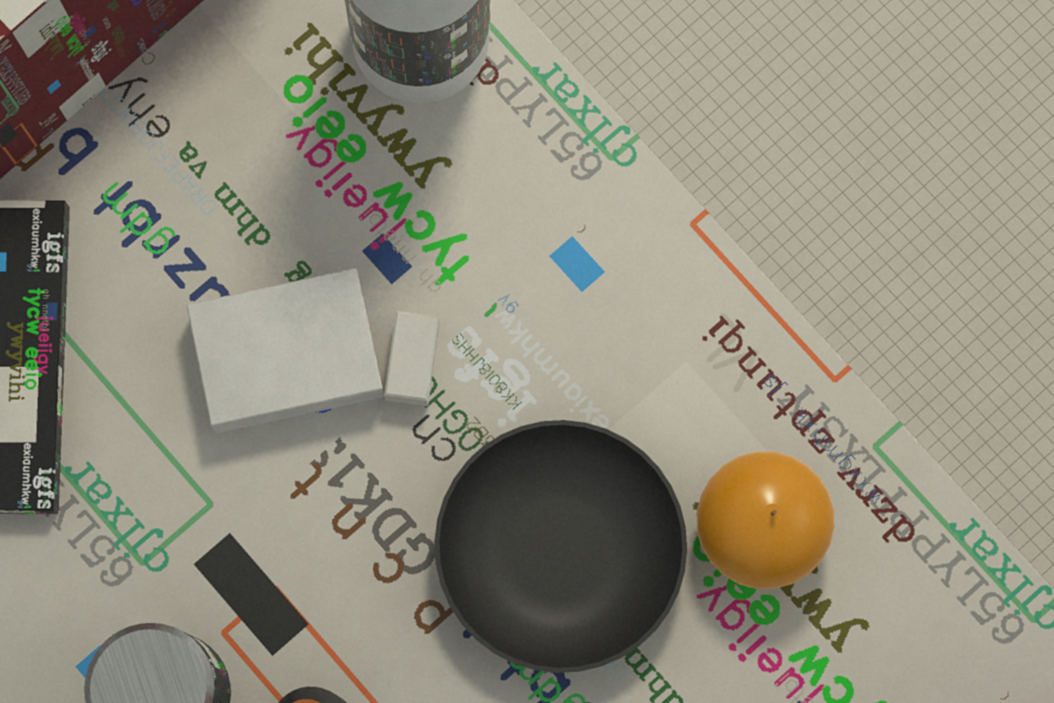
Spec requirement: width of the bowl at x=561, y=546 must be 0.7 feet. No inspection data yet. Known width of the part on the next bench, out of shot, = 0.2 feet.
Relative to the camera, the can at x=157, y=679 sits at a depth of 4.7 feet.
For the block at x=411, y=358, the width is 0.1 feet.
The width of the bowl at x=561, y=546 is 0.5 feet.
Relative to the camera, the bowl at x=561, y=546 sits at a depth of 5.1 feet.
